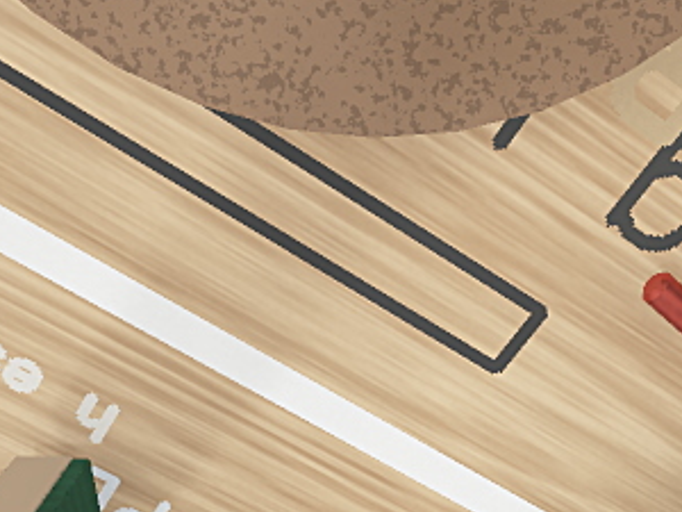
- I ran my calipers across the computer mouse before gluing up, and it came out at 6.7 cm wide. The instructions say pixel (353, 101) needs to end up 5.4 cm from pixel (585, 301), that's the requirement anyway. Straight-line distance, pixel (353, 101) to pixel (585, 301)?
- 3.4 cm
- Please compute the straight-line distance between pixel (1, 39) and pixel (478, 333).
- 5.8 cm
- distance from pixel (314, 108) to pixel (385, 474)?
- 4.8 cm
